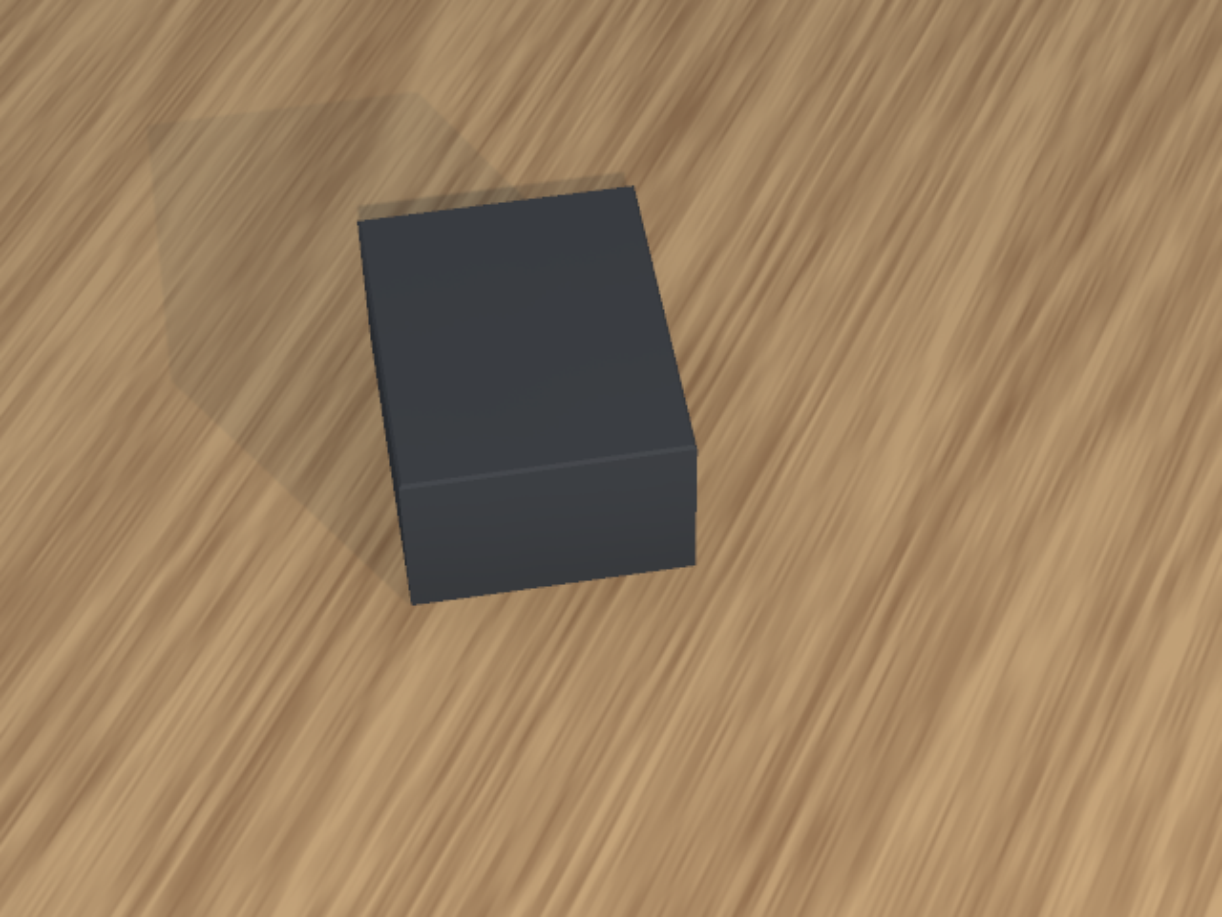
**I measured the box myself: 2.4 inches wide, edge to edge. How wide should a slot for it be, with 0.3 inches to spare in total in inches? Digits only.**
2.7

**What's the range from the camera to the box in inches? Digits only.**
23.3

